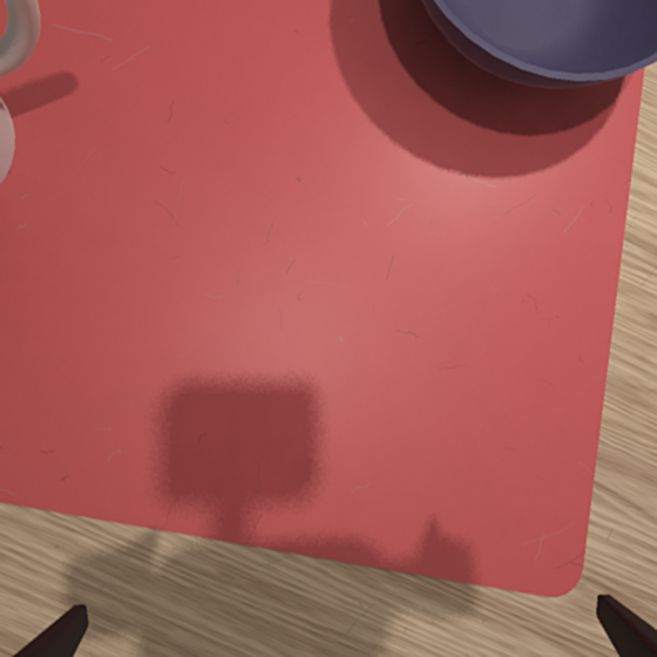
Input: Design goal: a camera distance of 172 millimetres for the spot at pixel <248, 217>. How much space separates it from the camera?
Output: 213 millimetres.
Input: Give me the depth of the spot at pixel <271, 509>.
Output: 200 millimetres.
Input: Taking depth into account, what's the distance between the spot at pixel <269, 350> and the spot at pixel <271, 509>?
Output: 66 millimetres.
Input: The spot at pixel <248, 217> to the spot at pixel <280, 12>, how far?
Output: 99 millimetres.
